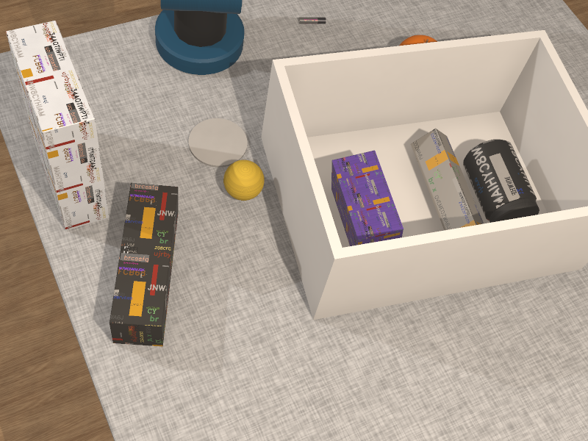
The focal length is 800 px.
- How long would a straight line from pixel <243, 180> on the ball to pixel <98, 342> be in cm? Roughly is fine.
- 28 cm.
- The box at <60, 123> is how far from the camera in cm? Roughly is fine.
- 90 cm.
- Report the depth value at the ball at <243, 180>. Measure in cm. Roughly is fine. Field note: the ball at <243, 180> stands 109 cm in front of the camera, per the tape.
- 109 cm.
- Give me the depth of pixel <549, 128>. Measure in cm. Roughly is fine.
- 115 cm.
